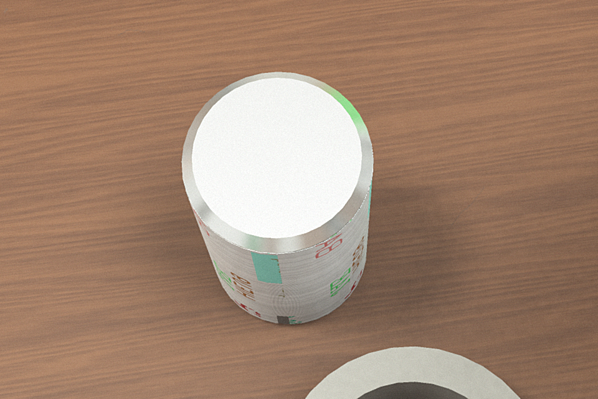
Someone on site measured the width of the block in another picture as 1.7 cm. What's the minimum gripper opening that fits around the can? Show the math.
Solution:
Depth ≈ 42.9 cm
Endpoints: (185, 190), (369, 204)
Span in the image = √((369 − 185)² + (204 − 190)²) = 185 px
Focal length ≈ 1240 px
Physical span = depth × span in the image ÷ focal length = 42.9 × 185 ÷ 1240 = 6.4 cm
